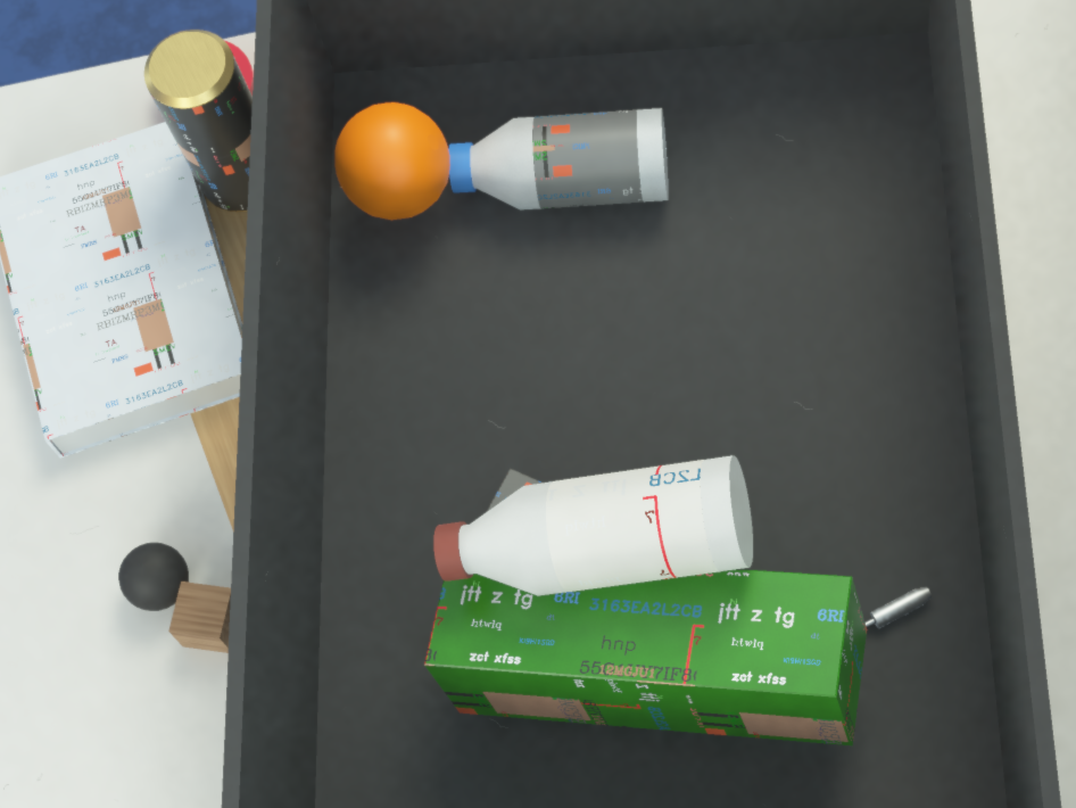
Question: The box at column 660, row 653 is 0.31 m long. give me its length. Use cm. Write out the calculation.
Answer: True size = 31.0 cm (as stated)
So the length is 31.0 cm.
